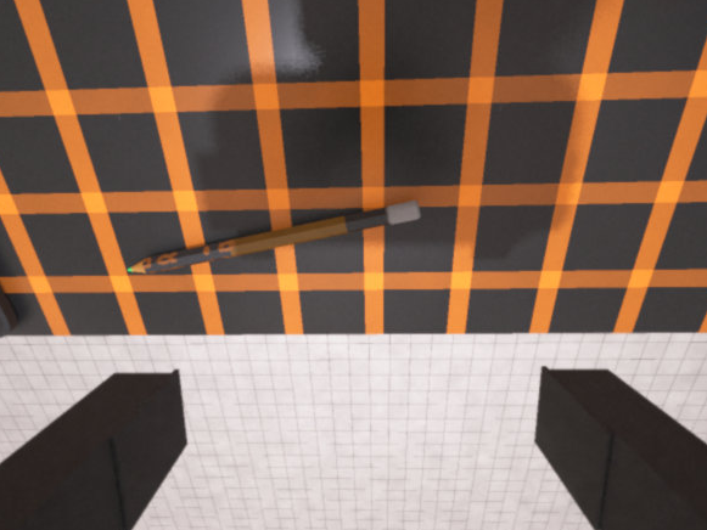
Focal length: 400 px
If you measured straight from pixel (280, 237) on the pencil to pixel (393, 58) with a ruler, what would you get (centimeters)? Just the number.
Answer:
8.4
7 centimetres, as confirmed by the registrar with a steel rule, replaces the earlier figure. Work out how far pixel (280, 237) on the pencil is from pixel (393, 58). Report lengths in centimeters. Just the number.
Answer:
7
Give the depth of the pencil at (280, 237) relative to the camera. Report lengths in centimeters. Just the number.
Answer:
14.5
